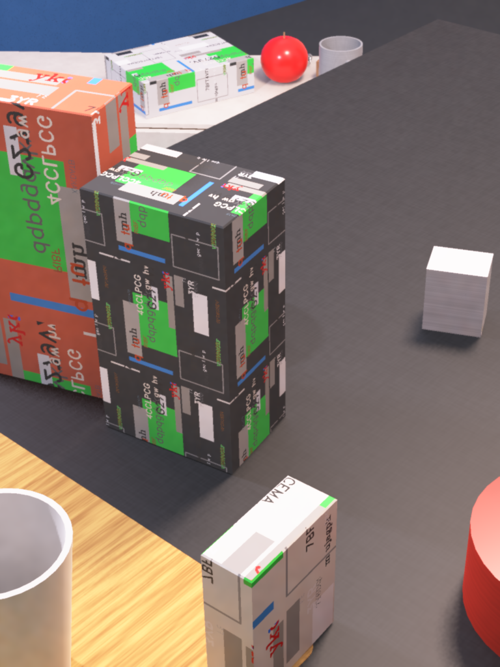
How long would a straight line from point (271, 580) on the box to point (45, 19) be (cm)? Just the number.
312.8

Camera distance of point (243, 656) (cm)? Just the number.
54.3

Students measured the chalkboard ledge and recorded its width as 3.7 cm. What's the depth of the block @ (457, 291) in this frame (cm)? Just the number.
79.9

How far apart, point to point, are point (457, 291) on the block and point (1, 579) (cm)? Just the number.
38

